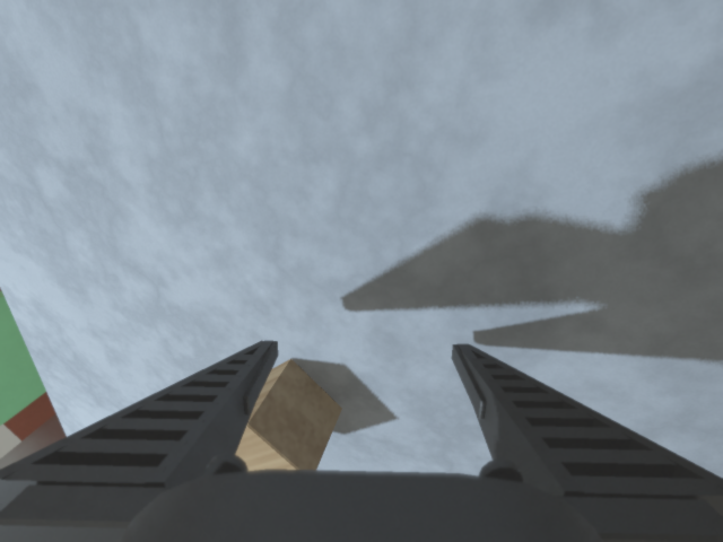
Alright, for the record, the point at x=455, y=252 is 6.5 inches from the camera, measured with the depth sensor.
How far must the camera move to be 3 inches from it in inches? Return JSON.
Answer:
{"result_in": 3.5}
